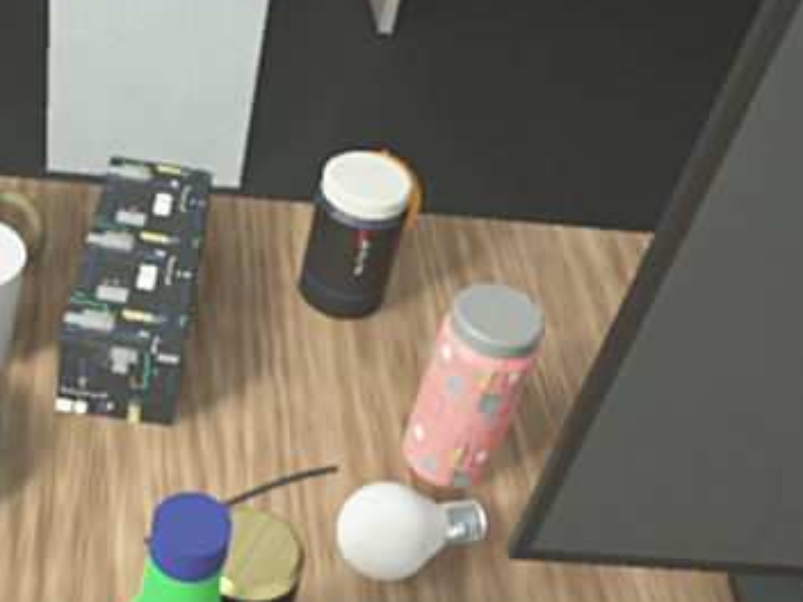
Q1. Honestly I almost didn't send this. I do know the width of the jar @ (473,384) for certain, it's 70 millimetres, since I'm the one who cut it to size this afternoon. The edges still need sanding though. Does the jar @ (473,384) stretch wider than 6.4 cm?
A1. Yes

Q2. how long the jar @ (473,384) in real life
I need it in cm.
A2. About 16.7 cm

